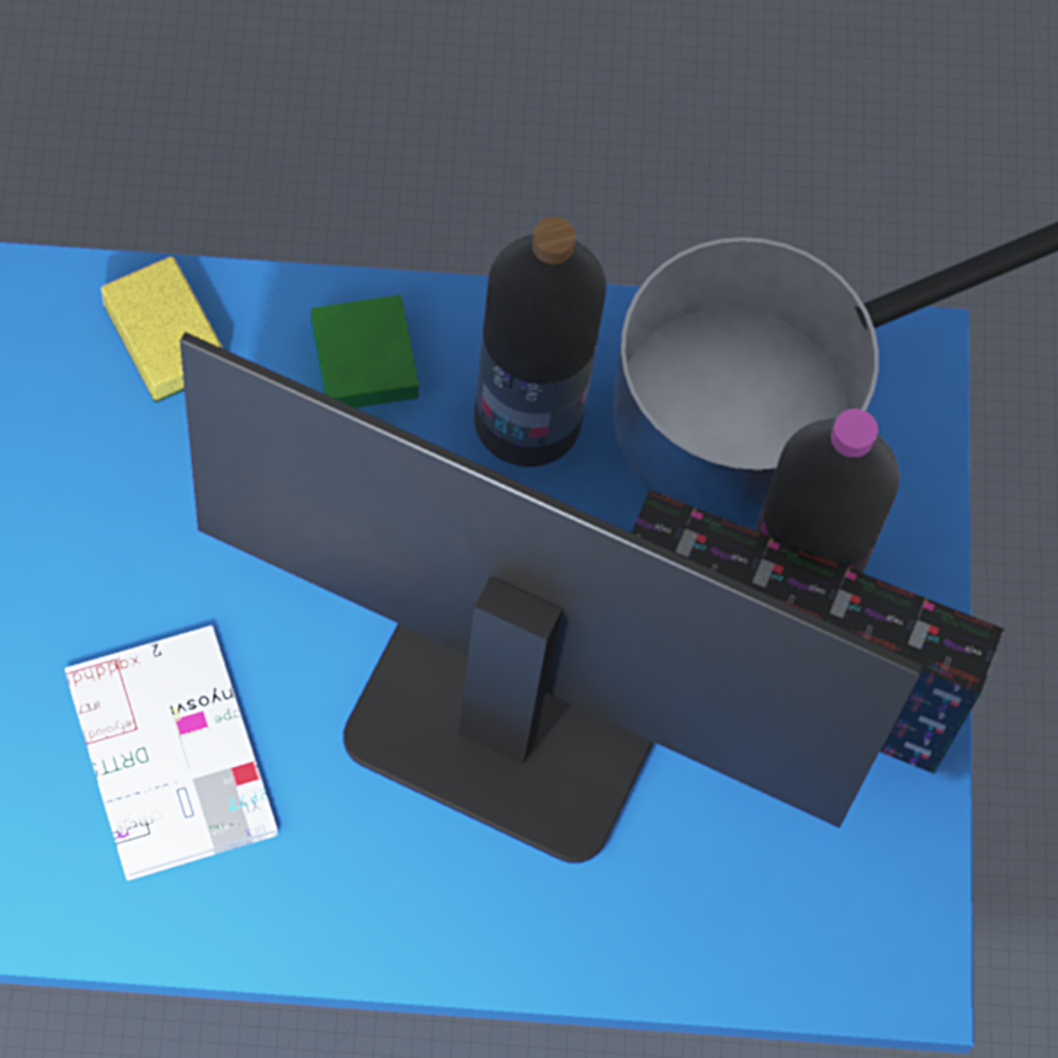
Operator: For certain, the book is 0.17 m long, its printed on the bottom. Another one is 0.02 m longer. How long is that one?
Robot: 0.19 m
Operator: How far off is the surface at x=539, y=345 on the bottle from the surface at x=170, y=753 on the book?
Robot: 0.41 m
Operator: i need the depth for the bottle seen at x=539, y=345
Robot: 2.21 m
